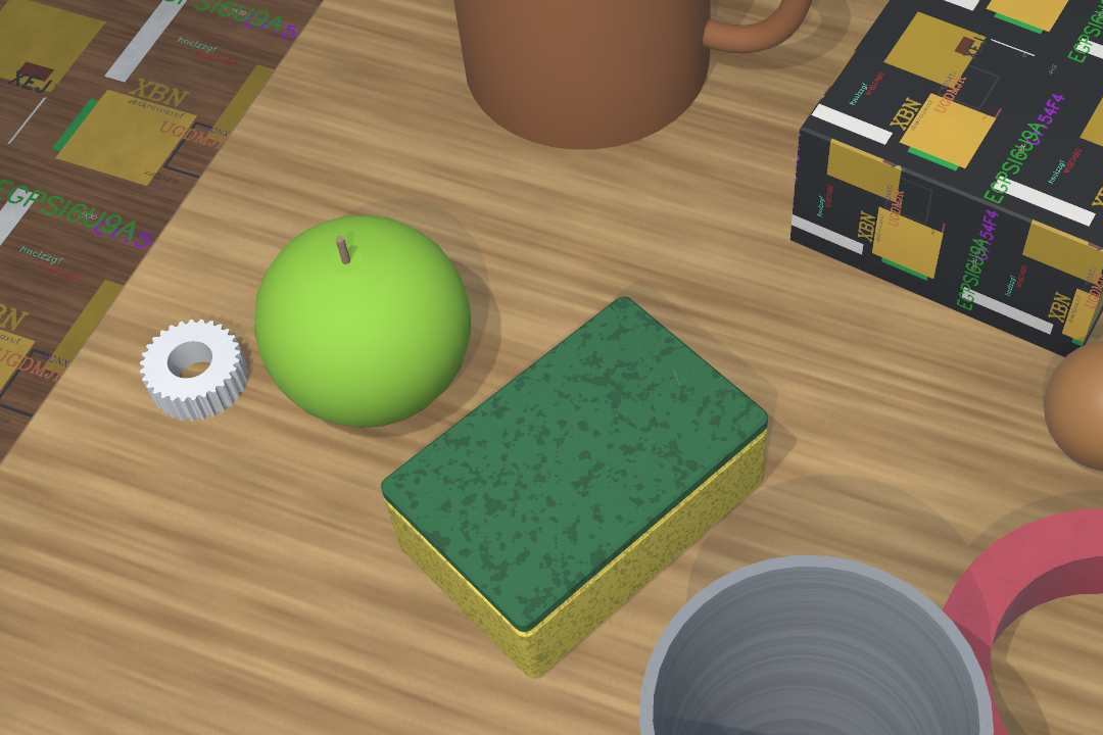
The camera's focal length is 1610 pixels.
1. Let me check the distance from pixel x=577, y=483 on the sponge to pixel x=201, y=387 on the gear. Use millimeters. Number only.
134
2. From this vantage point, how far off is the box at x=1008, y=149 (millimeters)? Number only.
493
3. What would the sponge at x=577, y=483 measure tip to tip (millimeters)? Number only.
101
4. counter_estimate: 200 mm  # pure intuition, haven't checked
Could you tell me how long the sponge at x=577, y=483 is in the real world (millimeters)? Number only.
101
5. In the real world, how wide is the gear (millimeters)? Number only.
31
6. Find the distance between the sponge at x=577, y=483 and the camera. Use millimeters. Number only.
453
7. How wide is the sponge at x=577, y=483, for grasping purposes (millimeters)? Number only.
71
